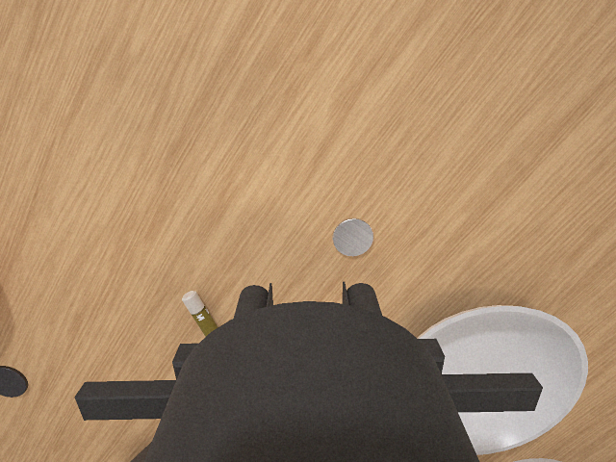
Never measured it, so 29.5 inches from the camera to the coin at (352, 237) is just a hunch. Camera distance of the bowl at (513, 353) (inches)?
8.2 inches

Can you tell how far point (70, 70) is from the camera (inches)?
6.1 inches

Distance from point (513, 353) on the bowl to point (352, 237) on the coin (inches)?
4.7 inches

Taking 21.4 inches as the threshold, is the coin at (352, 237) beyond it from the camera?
no

